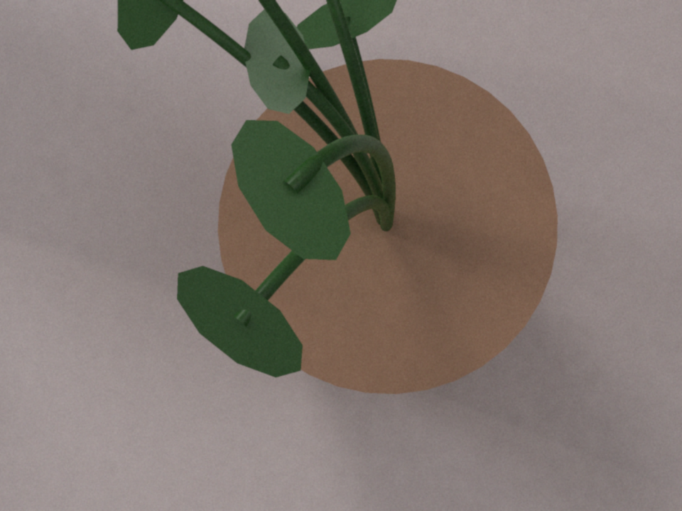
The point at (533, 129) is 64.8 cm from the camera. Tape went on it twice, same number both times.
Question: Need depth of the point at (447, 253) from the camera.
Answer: Around 53.2 cm

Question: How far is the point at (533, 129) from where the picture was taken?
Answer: 64.8 cm

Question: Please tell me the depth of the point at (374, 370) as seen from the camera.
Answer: Around 52.6 cm

